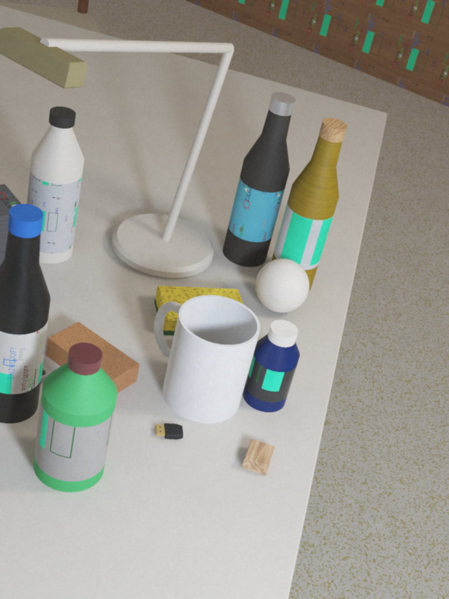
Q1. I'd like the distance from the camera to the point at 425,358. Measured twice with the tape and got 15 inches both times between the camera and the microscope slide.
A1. Relative to the camera, the point at 425,358 sits at a depth of 98.9 inches.

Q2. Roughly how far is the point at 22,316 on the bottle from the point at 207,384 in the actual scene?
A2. The straight-line distance between the point at 22,316 on the bottle and the point at 207,384 is 8.3 inches.

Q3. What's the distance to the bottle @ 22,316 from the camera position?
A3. Relative to the camera, the bottle @ 22,316 sits at a depth of 35.9 inches.

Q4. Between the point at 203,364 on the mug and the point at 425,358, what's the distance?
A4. The Euclidean distance from the point at 203,364 on the mug to the point at 425,358 measures 63.2 inches.

